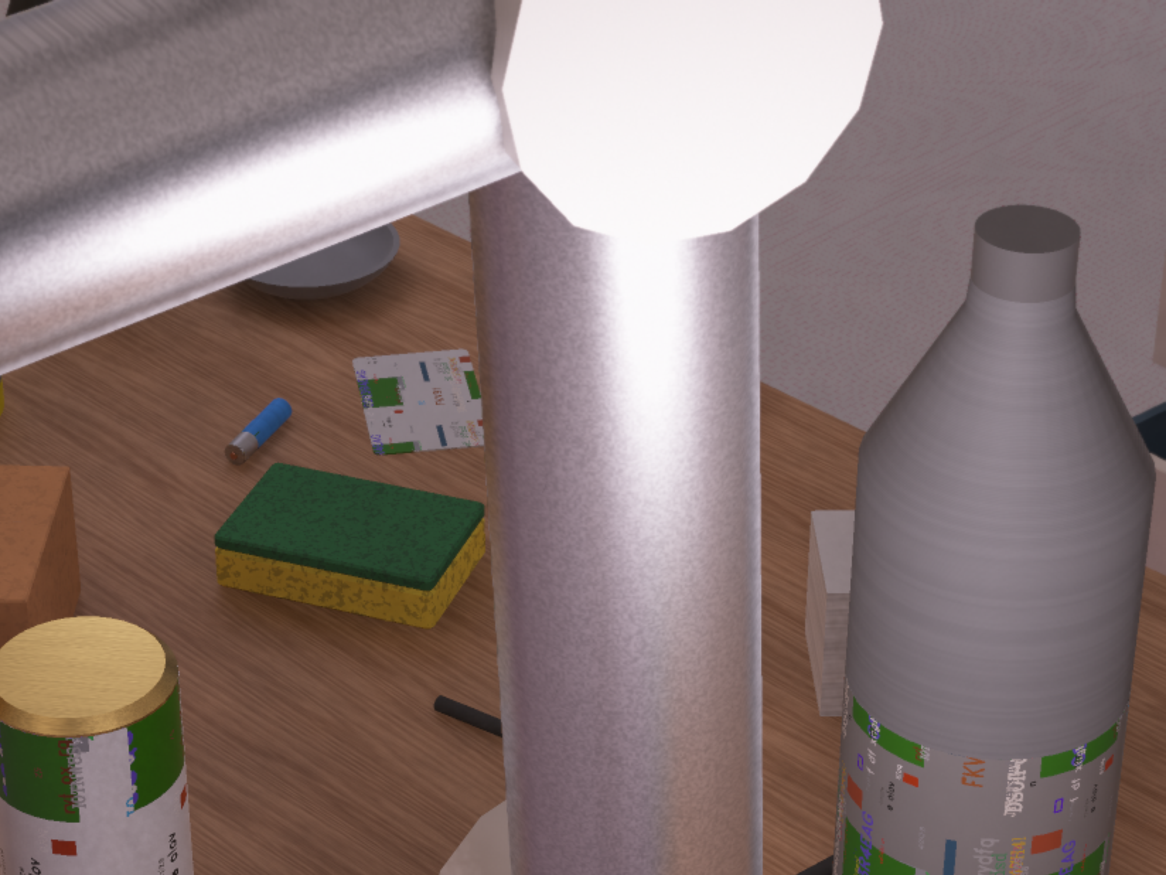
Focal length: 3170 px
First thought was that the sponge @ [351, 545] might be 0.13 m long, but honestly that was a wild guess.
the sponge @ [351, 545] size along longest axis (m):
0.1
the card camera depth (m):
1.43
